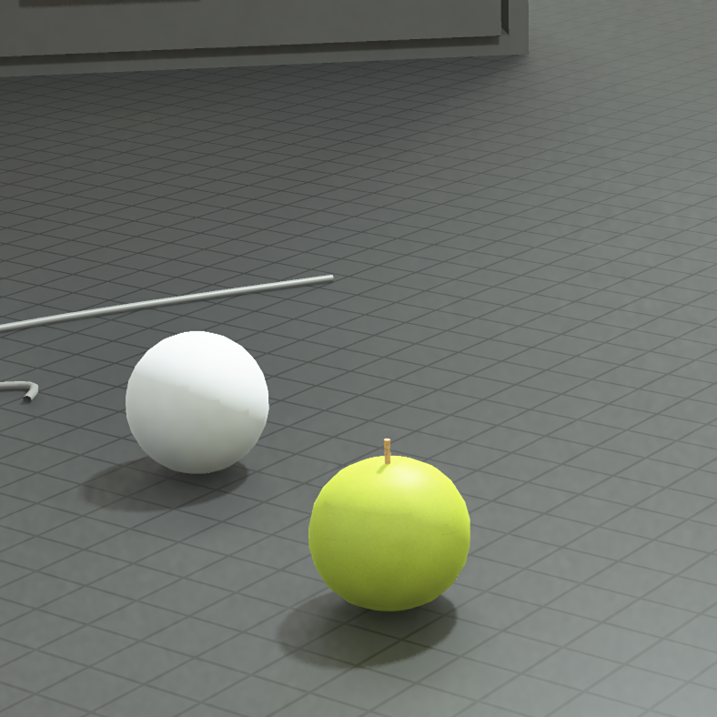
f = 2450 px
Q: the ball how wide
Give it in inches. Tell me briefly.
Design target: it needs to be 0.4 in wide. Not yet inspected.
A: Probably around 2.6 in.
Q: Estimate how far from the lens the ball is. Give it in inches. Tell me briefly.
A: The ball sits about 43.9 in away.
